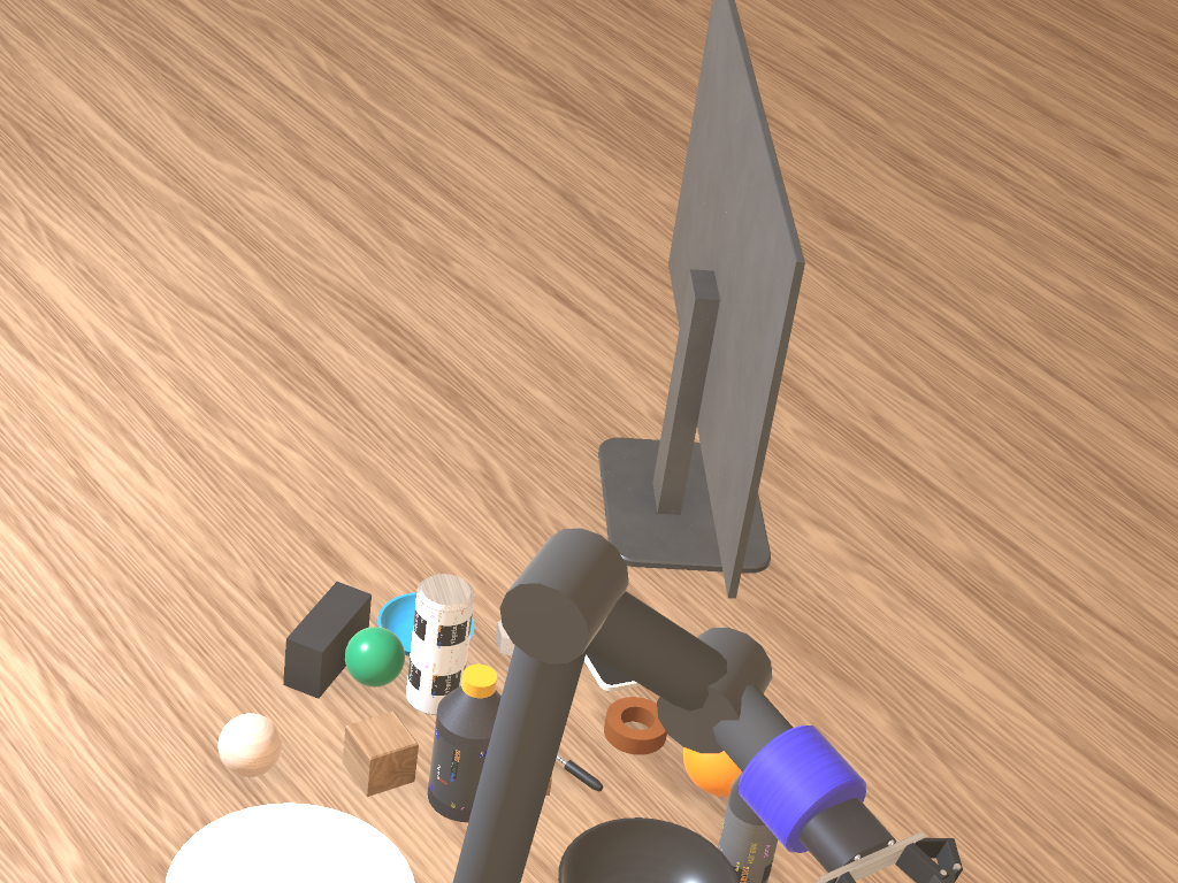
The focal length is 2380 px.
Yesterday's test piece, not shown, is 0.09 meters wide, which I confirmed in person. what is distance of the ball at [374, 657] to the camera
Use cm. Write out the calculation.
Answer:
True size ≈ 5.5 cm
Opposite edges: (345, 657), (404, 657)
Apparent size = 404 - 345 = 59 px
Depth = focal length × true size / apparent size = 2380 × 5.5 / 59 = 221.9 cm
